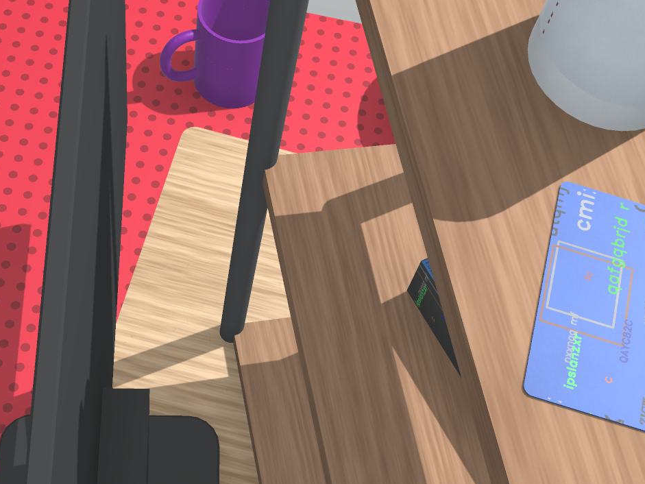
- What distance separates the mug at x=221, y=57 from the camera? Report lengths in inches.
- 38 in
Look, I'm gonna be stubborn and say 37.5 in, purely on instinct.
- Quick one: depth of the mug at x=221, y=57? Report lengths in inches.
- 38 in
